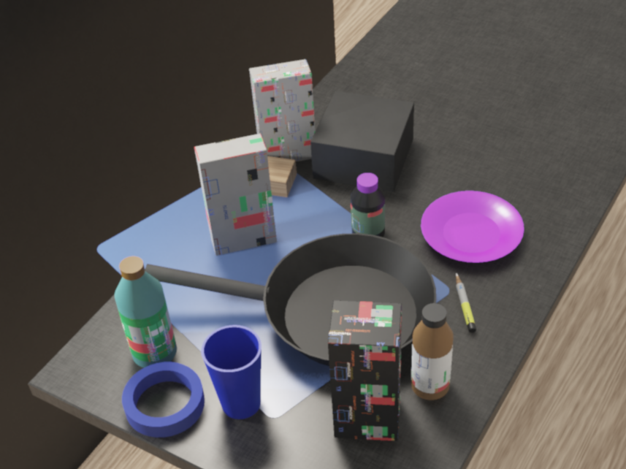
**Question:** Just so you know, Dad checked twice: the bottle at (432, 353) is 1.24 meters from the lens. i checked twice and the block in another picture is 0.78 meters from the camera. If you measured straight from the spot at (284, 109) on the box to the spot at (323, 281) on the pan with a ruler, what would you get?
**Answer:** approx. 0.3 meters

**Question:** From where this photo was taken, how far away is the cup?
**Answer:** approx. 1.28 meters

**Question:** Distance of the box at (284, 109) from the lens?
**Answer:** approx. 1.56 meters

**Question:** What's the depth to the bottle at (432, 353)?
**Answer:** 1.24 meters

